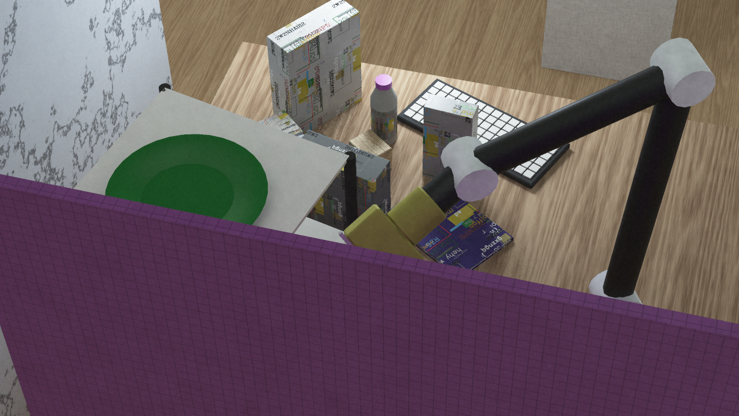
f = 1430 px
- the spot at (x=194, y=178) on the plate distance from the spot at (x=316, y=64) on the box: 0.55 m.
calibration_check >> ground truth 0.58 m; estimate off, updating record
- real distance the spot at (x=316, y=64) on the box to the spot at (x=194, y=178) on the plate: 0.58 m.
